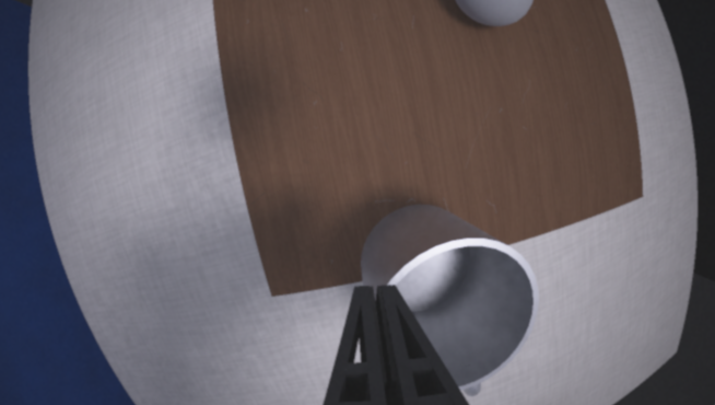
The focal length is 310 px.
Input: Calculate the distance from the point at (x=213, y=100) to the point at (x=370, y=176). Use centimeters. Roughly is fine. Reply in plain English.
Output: It comes to 12 cm.
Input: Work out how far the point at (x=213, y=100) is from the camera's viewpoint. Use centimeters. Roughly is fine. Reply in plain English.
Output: Close to 19 cm.
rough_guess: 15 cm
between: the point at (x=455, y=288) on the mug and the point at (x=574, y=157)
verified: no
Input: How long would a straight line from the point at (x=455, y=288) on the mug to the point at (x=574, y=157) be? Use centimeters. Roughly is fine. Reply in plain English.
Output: It's about 14 cm.
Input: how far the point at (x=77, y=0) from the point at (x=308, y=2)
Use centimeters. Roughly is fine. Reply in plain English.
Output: Just about 25 cm.
